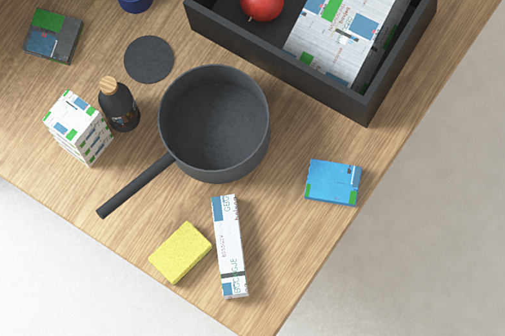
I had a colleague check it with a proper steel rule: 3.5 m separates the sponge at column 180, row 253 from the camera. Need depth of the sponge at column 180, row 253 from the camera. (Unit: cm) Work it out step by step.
Distance from the camera = 350.0 cm (given)
No estimate is needed, so the answer is 350.0 cm.
